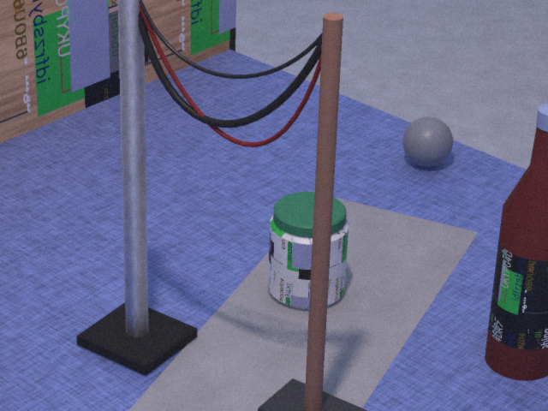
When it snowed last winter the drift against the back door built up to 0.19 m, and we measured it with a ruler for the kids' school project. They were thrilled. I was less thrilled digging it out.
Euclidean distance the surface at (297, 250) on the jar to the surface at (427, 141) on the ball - 0.38 m
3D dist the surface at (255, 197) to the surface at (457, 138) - 2.13 m
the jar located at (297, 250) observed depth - 1.67 m
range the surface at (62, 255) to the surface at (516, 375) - 0.56 m
